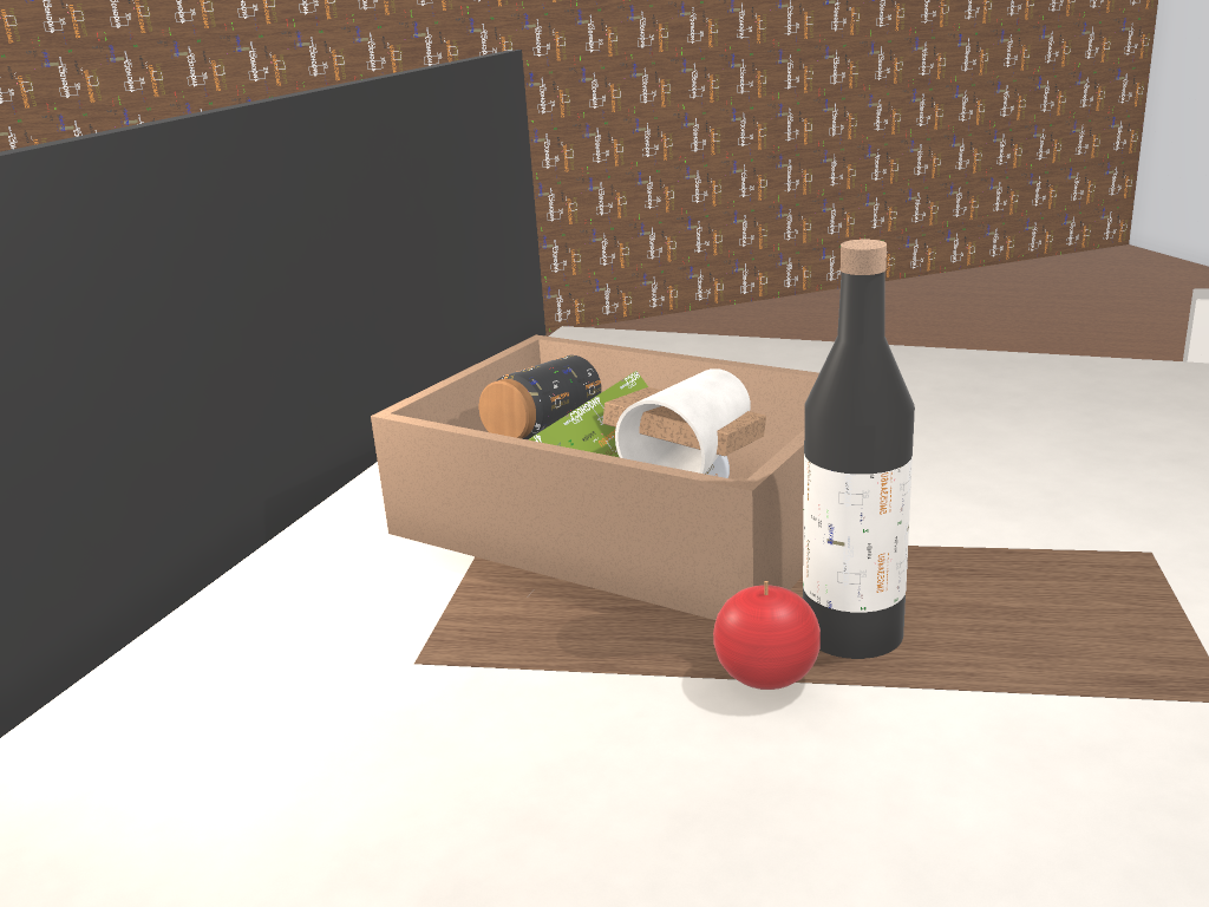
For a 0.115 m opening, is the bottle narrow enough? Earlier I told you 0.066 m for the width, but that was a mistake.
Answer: Yep
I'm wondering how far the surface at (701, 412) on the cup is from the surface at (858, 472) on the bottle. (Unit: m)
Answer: 0.199 m
